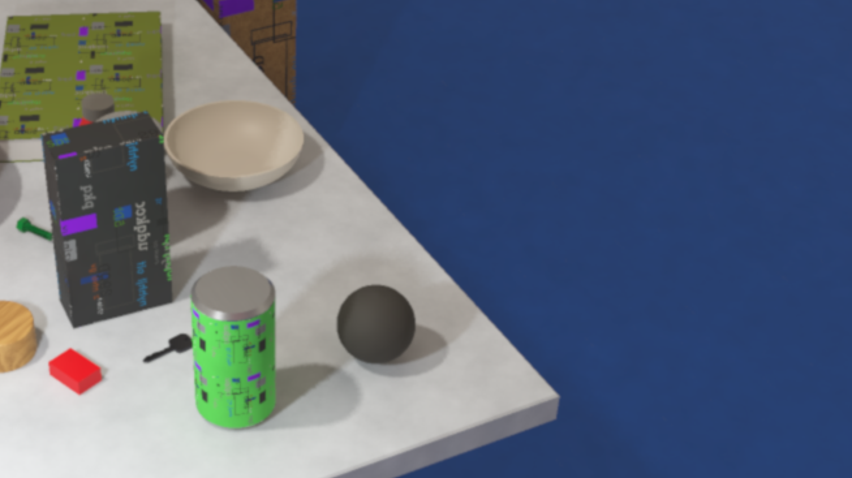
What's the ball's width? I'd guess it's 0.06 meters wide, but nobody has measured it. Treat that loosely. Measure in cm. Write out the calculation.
Depth ≈ 126.8 cm
Edges: (336, 324), (414, 324)
Size in the image = 414 − 336 = 78 px
Focal length ≈ 1530 px
Actual size = depth × size in the image / focal length = 126.8 × 78 / 1530 = 6.5 cm
